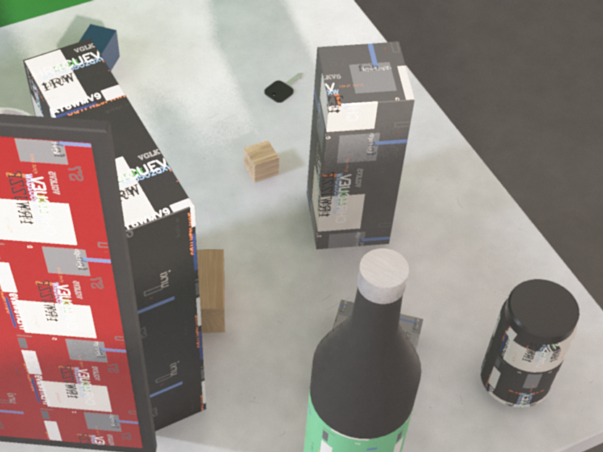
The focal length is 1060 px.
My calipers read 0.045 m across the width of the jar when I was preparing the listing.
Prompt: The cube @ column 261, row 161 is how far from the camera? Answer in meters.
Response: 0.797 m

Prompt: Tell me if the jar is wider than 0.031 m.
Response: yep

